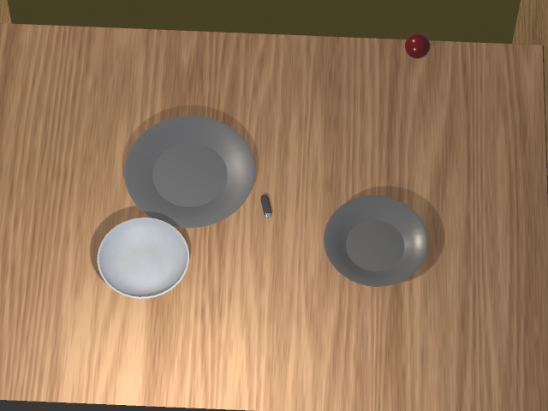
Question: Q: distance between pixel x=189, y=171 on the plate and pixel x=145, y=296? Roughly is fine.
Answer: 25 cm

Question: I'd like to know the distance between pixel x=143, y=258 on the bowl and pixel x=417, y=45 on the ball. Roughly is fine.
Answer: 59 cm

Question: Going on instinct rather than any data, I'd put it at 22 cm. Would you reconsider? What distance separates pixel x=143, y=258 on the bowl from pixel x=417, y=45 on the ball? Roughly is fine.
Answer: 59 cm

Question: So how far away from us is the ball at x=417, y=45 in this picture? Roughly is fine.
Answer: 321 cm

